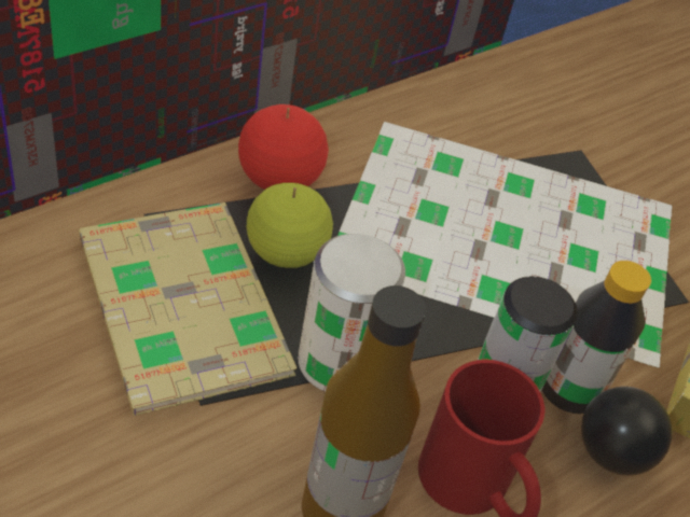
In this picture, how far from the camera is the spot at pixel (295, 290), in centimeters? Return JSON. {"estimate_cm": 84.7}
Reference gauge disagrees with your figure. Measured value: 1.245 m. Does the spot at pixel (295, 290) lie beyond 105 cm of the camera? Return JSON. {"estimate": true}
